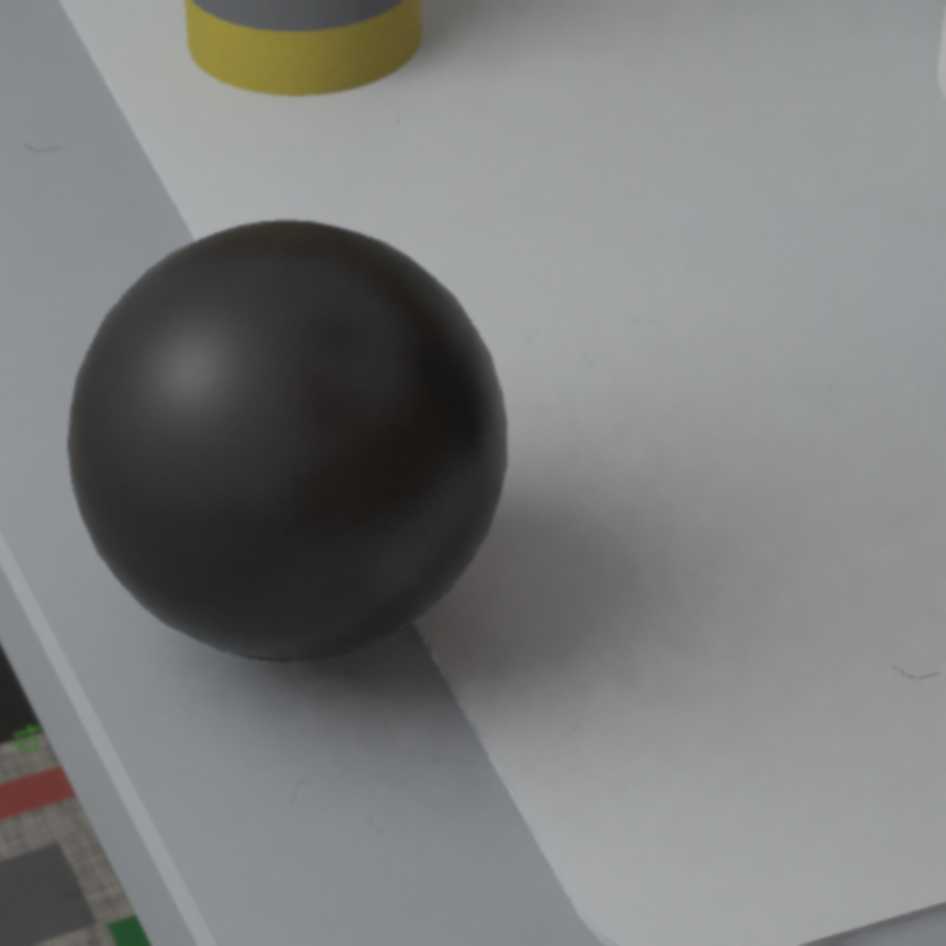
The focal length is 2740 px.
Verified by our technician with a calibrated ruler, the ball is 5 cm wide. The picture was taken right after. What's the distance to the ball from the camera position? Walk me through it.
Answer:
True size = 5.0 cm, as given
Endpoints: (132, 285), (443, 596)
Size in pixels = √((443 - 132)² + (596 - 285)²) = 440 px
Depth = focal length · true size / size in pixels = 2740 · 5.0 / 440 = 31.1 cm
